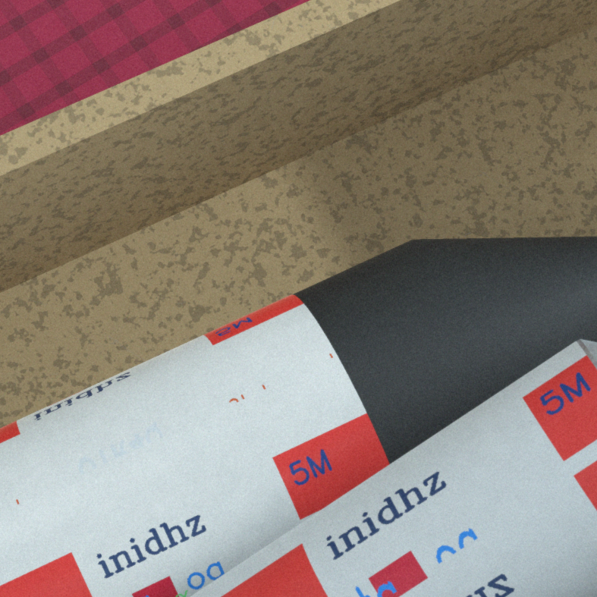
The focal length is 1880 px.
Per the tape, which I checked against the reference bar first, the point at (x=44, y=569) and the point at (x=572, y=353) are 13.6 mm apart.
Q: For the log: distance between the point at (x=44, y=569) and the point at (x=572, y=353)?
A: I think there's been a mix-up: it looks like 13.6cm, not 13.6 mm.
